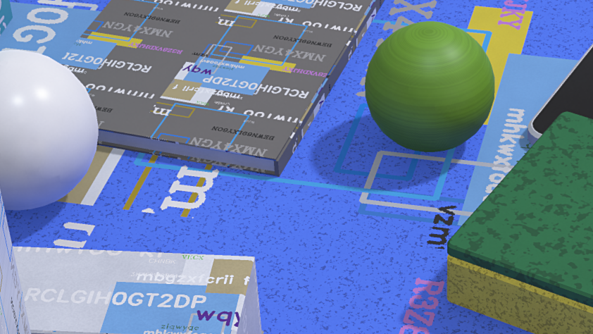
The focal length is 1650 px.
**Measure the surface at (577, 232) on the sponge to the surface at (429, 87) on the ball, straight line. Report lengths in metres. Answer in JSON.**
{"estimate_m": 0.099}

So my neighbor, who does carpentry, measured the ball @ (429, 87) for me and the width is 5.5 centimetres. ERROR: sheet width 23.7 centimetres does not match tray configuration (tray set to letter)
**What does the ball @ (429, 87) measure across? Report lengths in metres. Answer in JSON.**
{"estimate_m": 0.055}

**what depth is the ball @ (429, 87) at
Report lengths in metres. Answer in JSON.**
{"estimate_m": 0.691}

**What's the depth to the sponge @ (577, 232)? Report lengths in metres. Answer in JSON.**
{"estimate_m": 0.637}

